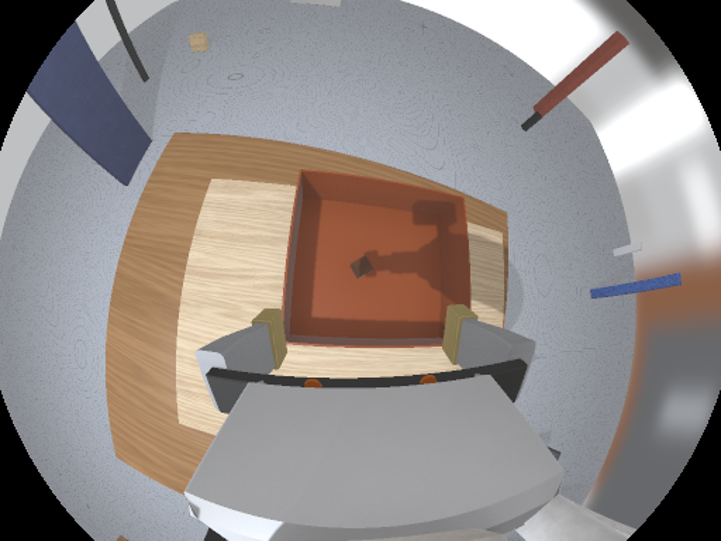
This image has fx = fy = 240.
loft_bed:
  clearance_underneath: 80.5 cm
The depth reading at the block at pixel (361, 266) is 32.7 cm.
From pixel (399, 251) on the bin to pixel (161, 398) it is 47.1 cm.
